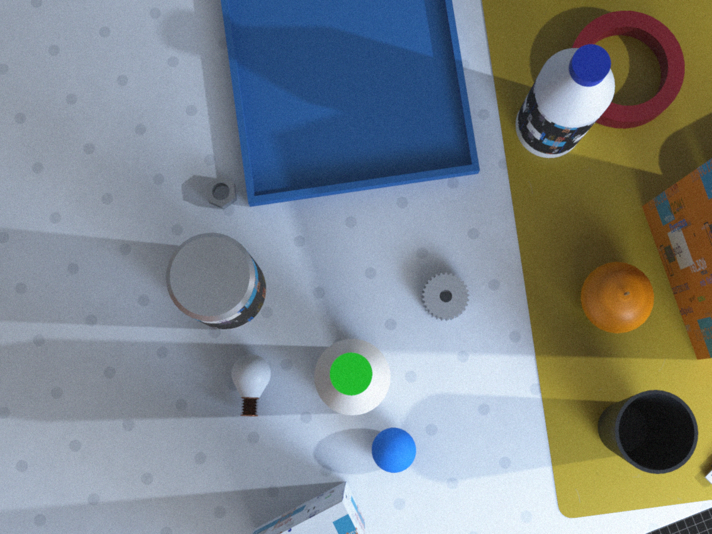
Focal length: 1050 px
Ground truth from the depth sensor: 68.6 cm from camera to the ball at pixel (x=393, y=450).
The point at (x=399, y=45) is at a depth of 74.9 cm.
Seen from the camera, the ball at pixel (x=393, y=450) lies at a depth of 68.6 cm.
